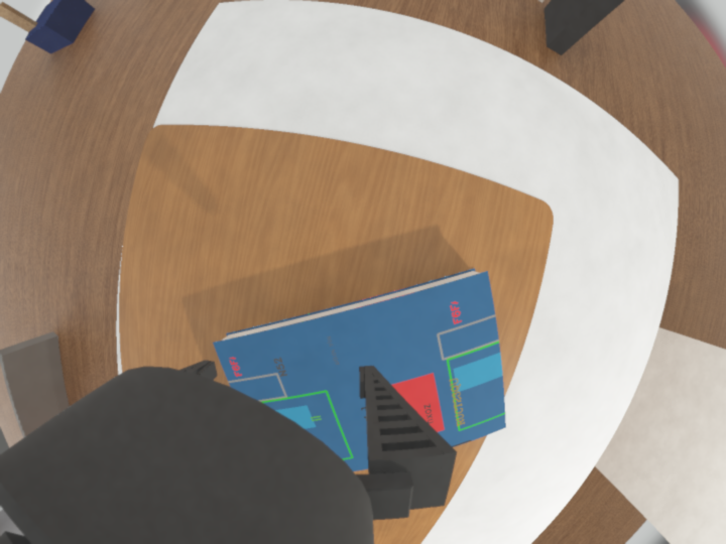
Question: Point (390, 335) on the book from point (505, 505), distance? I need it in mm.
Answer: 275

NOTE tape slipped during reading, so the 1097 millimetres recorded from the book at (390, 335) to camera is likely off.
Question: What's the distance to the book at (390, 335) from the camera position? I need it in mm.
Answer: 170

